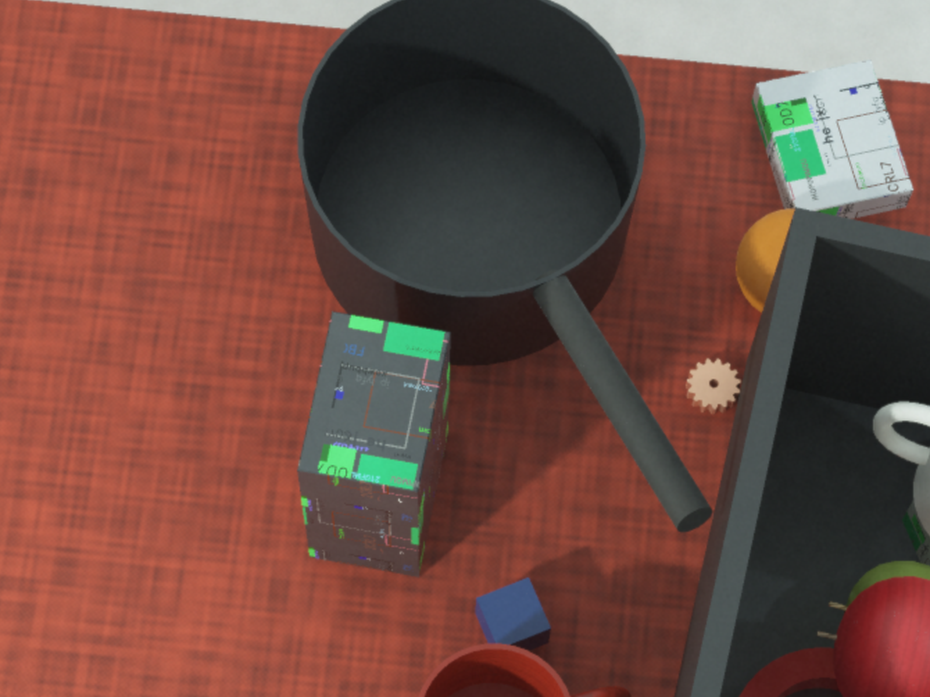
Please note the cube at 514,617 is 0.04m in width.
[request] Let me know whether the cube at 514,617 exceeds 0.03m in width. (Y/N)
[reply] Y.
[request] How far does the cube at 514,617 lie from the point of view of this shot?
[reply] About 1.62m.
